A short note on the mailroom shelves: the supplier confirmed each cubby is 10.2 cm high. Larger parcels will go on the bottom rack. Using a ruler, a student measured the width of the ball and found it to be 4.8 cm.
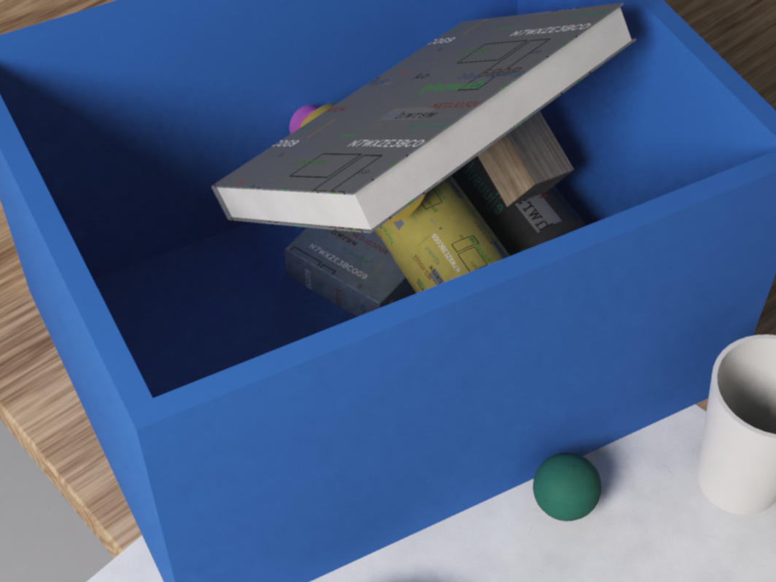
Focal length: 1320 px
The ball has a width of 4.8 cm.
